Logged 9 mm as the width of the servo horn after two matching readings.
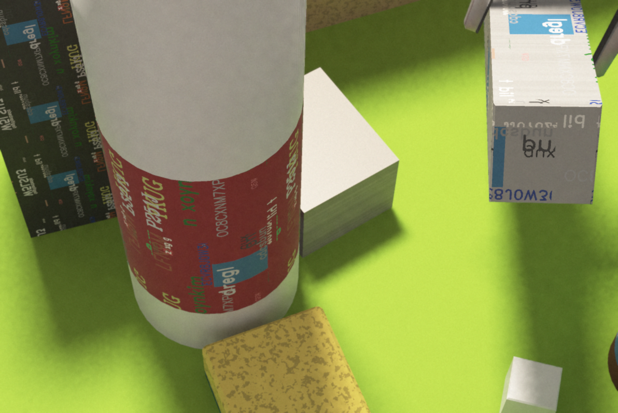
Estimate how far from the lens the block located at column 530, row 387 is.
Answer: Maybe 559 mm.
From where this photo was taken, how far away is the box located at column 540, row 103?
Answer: Somewhere near 453 mm.
